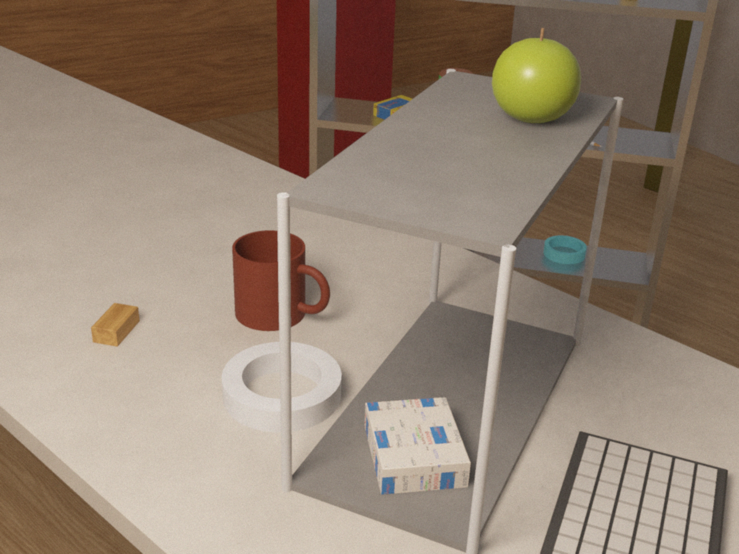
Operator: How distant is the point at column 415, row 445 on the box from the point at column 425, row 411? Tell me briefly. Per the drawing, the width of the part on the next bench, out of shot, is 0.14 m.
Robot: Straight line: 0.049 m.
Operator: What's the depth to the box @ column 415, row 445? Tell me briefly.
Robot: Somewhere near 0.794 m.
